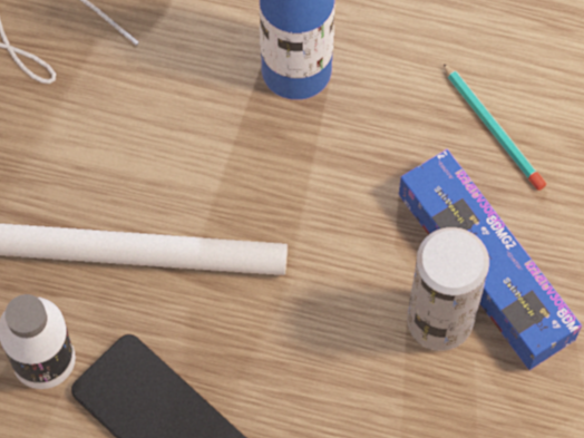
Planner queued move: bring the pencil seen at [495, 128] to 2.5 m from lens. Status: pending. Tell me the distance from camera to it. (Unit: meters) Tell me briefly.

About 1.48 m.

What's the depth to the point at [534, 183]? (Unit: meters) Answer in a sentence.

I'd estimate 1.47 m.

